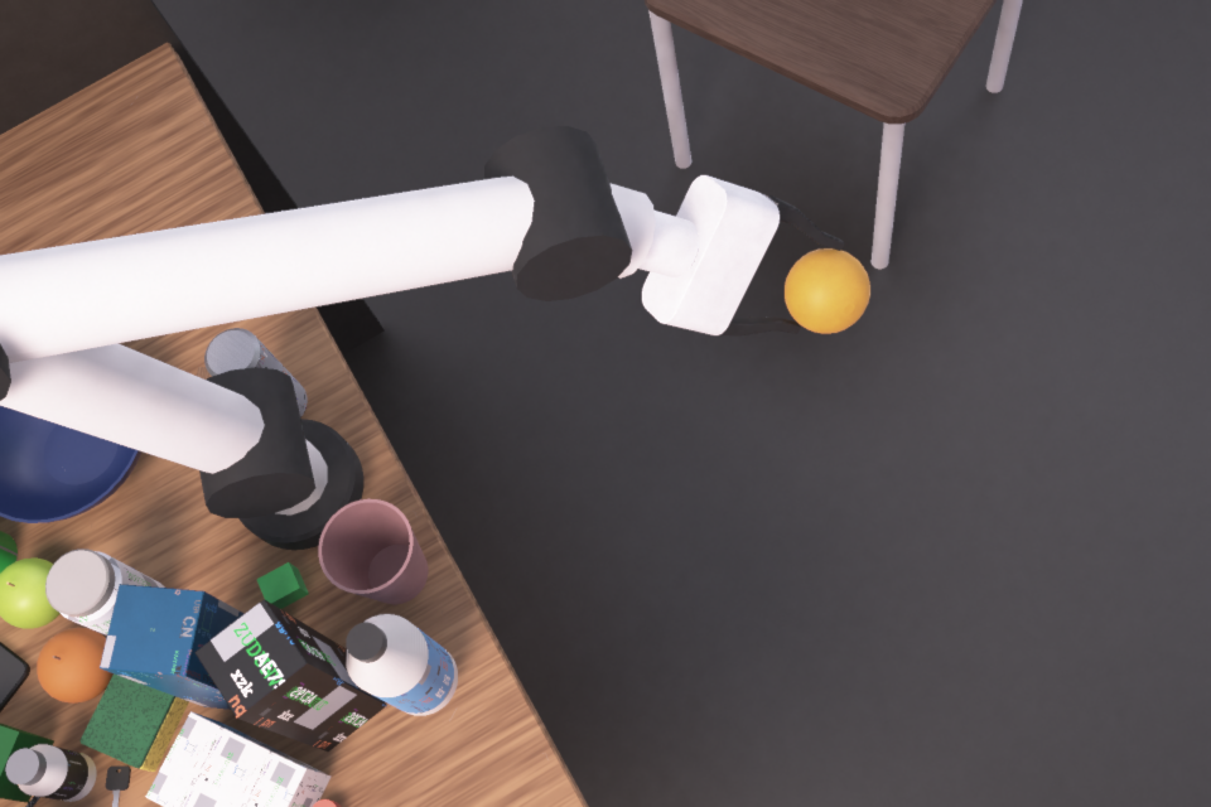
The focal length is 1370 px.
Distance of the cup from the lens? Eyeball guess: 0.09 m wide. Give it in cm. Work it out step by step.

True size ≈ 9.7 cm
Opposite edges: (321, 533), (427, 564)
Apparent size = √((427 - 321)² + (564 - 533)²) = 110 px
Distance from the camera = focal length × true size / apparent size = 1370 × 9.7 / 110 = 120.8 cm
